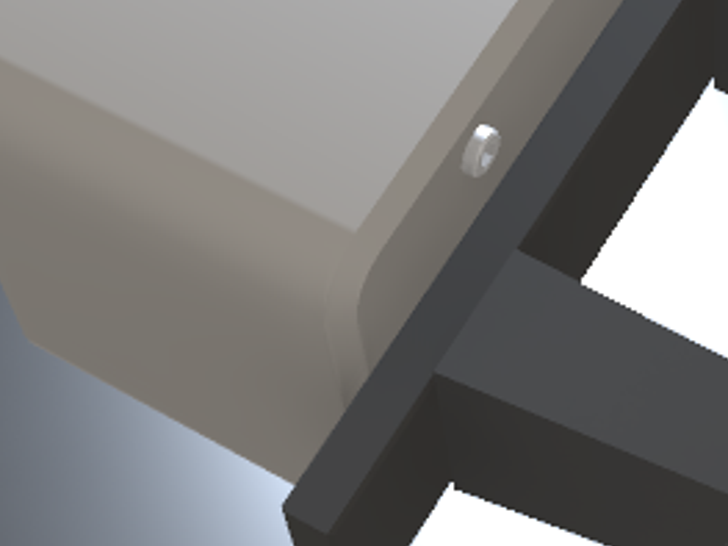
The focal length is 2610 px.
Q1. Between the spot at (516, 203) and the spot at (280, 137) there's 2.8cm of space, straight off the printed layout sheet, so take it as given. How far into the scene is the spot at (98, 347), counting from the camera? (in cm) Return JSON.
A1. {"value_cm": 28.7}

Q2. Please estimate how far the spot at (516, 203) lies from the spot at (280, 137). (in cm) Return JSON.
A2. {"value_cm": 2.8}

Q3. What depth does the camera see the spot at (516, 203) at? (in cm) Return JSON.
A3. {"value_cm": 26.1}

